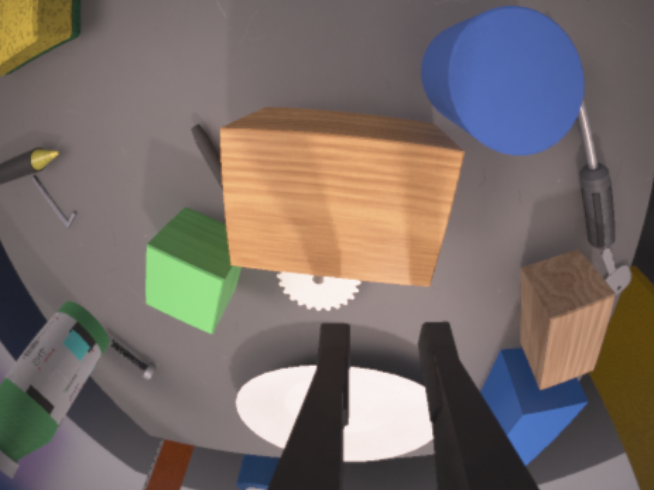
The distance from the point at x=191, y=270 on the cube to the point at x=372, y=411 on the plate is 183 mm.
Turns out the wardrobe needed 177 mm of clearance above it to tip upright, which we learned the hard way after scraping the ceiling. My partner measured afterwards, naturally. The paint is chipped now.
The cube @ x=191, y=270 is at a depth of 127 mm.
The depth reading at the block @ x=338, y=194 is 93 mm.
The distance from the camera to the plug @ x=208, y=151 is 133 mm.
